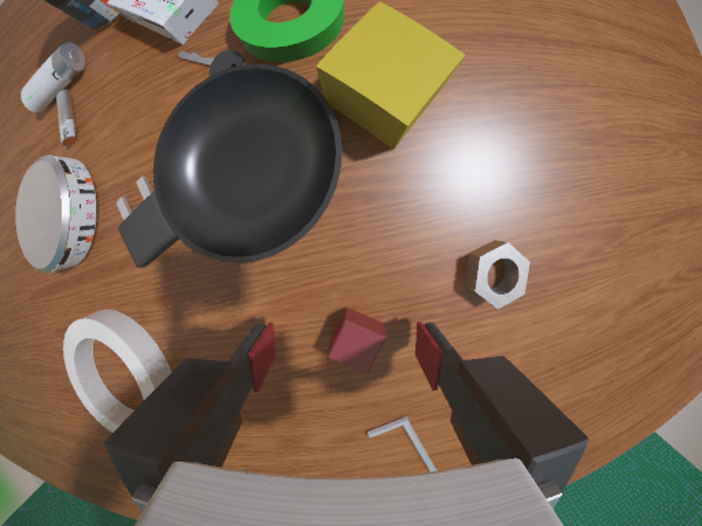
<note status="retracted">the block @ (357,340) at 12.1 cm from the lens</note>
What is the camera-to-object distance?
15.1 cm.

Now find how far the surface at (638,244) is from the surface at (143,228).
34.8 cm.

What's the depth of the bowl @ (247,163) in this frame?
15.6 cm.

